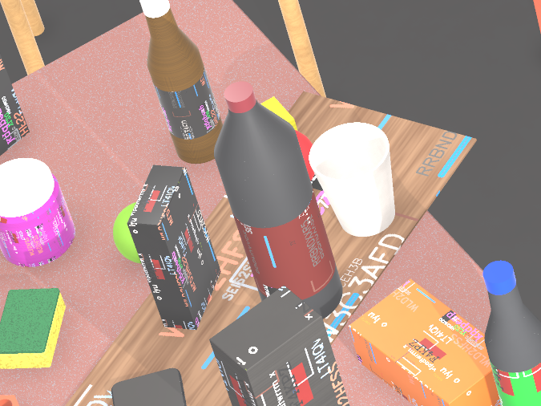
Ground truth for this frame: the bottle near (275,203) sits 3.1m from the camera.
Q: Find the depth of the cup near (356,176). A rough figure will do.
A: 3.3m
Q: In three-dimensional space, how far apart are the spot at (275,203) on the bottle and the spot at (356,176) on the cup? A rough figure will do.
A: 0.2m
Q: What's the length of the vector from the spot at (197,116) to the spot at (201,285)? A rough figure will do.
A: 0.2m
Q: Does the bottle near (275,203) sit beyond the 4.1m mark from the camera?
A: no
